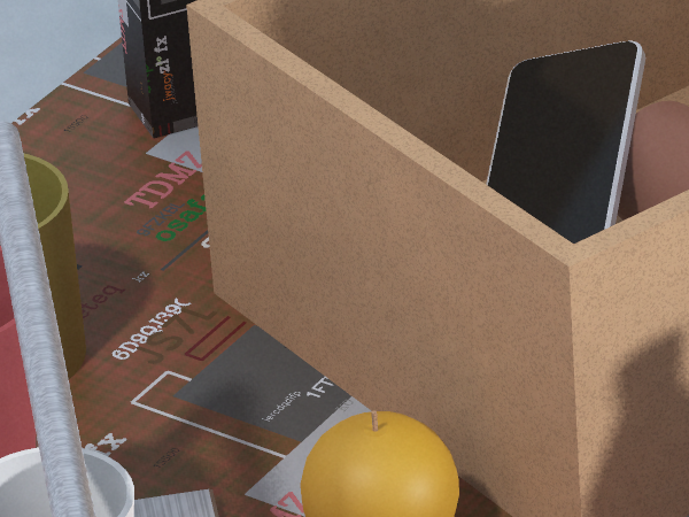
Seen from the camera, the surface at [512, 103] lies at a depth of 8.4 ft.
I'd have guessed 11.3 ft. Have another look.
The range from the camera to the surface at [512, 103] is 8.4 ft.
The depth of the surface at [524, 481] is 7.8 ft.
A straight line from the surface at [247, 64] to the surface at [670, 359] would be 0.9 ft long.
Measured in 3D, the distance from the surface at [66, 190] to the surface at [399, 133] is 0.7 ft.
